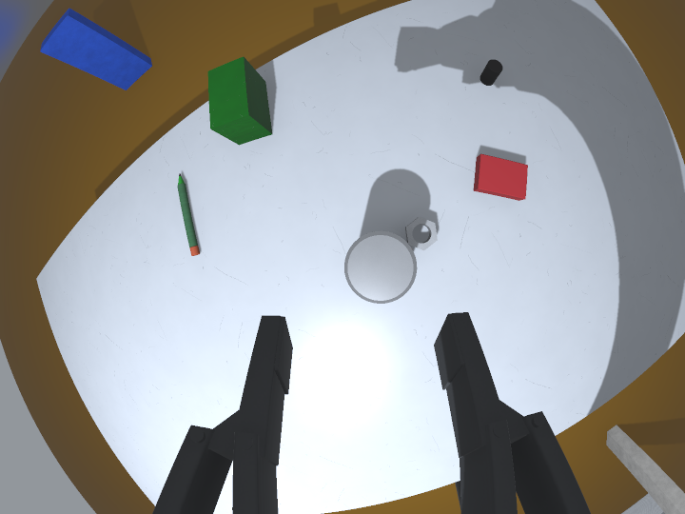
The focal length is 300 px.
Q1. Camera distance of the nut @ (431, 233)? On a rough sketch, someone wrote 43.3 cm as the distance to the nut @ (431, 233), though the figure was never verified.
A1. Approximately 37 cm.

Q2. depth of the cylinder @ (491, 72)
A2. Approximately 32.1 cm.

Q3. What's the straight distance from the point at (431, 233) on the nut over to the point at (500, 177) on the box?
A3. Approximately 12.4 cm.

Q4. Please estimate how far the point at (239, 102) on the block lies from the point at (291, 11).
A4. Approximately 115.2 cm.

